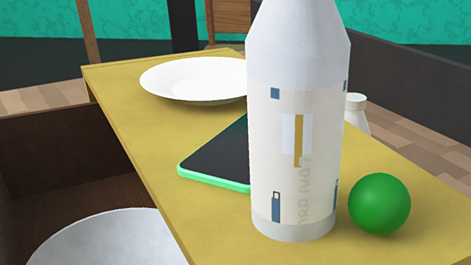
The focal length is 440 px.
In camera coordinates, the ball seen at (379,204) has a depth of 285 millimeters.
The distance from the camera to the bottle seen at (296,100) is 246 millimeters.
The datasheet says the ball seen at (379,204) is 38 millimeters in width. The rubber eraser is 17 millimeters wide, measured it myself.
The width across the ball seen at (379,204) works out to 38 millimeters.
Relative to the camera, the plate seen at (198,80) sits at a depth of 508 millimeters.
